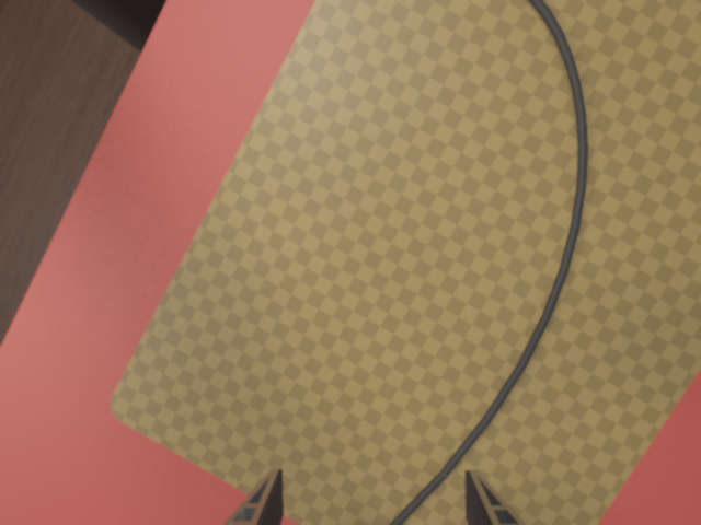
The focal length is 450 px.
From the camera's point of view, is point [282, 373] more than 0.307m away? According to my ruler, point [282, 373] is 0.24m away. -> No.
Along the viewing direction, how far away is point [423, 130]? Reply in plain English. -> In camera coordinates, point [423, 130] has a depth of 0.226m.
